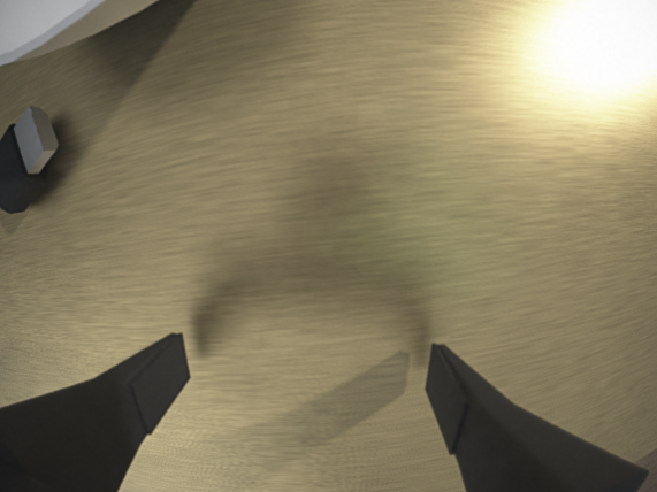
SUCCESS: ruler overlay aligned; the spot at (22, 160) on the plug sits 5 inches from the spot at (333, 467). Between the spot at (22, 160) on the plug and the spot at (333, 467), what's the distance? 5 inches
